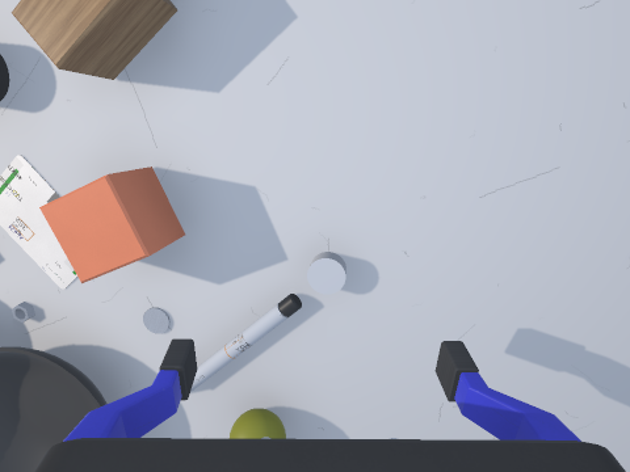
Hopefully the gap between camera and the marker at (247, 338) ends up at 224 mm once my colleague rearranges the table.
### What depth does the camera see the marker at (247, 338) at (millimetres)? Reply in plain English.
In camera coordinates, the marker at (247, 338) has a depth of 263 mm.

